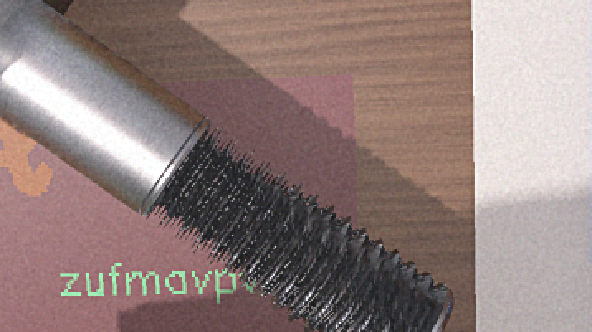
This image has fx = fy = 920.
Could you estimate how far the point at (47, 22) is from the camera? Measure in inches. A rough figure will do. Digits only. 6
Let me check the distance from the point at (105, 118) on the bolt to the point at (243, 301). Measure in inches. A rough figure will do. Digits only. 2
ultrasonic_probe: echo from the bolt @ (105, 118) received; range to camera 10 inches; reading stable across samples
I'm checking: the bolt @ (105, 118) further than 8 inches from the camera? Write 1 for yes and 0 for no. 1
